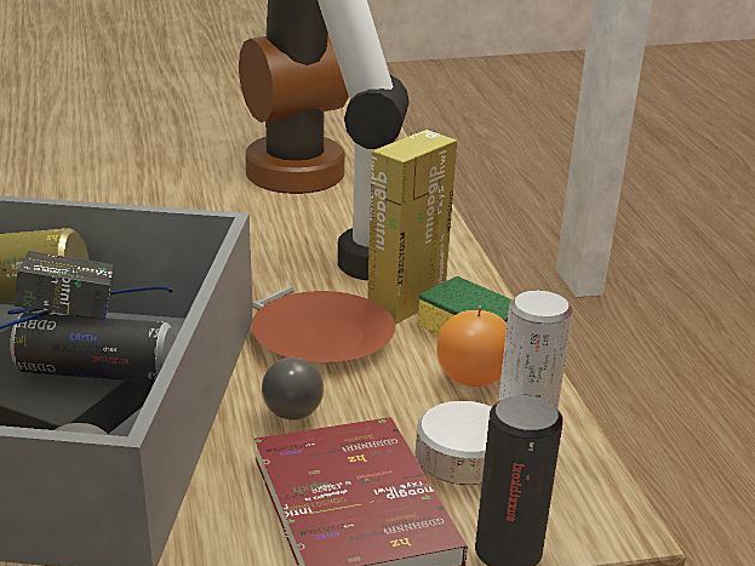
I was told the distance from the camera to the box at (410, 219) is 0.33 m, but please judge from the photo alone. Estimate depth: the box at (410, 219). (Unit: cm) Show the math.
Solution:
Real size ≈ 18.7 cm
Edge pixels: (405, 319), (415, 134)
Size in the image = √((415 − 405)² + (319 − 134)²) = 185 px
Focal length ≈ 1140 px
Depth = focal length × real size ÷ size in the image = 1140 × 18.7 ÷ 185 = 115.2 cm
